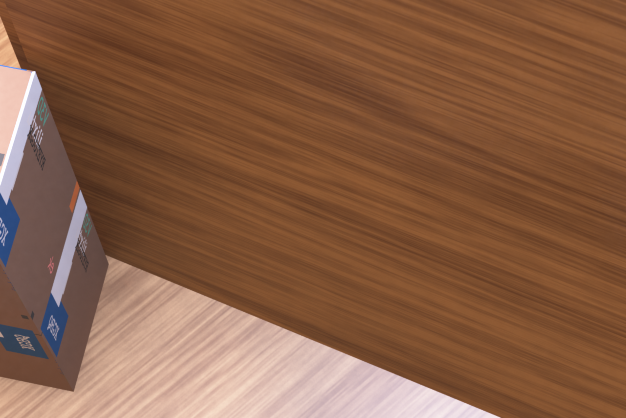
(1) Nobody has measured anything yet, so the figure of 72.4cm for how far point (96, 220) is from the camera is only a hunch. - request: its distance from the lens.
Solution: ~71cm.
